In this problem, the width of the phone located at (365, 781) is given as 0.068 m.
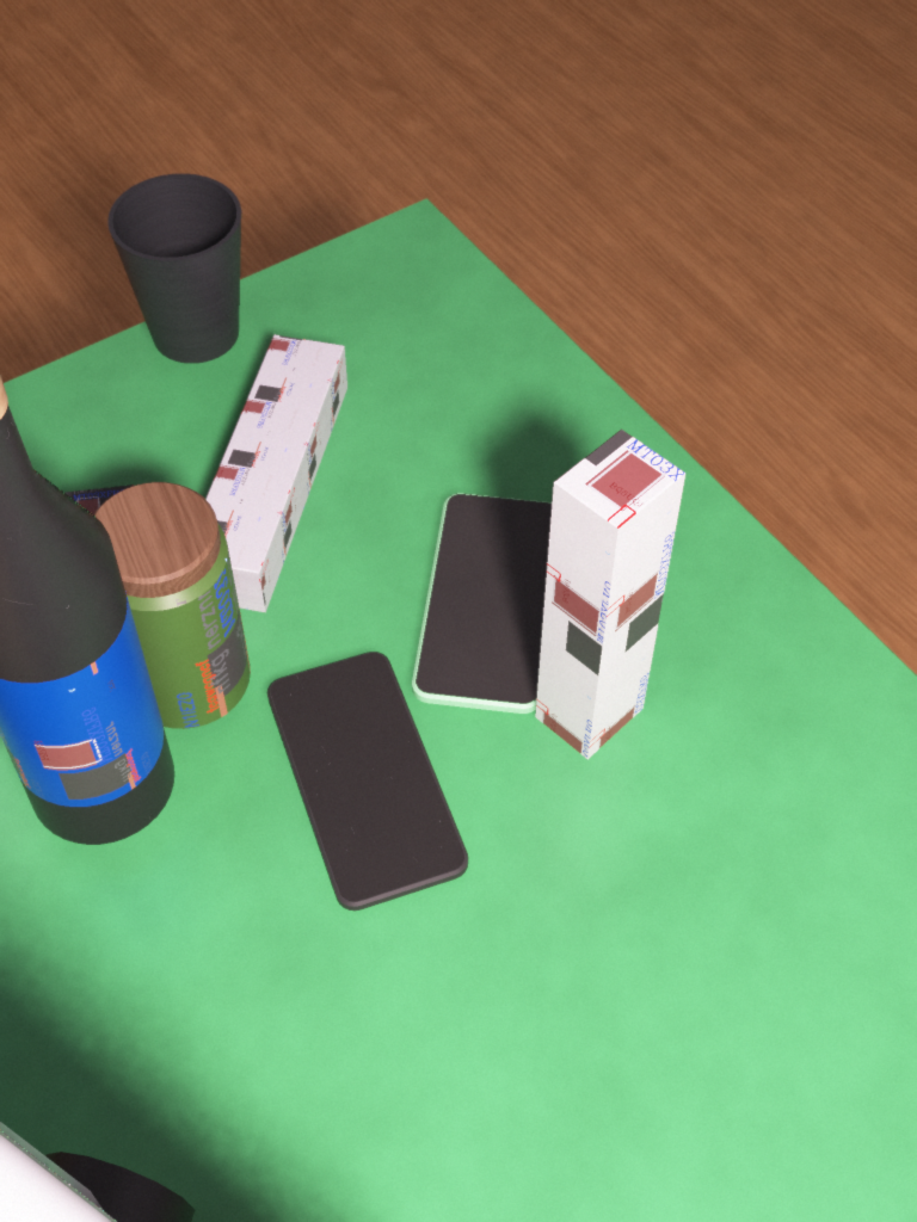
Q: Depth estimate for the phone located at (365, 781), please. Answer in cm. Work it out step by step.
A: Actual size ≈ 6.8 cm (from the question)
Endpoints: (303, 800), (427, 757)
Size in the image = √((427 − 303)² + (800 − 757)²) = 131 px
Focal length ≈ 1570 px
Distance = focal length × actual size ÷ size in the image = 1570 × 6.8 ÷ 131 = 81.5 cm
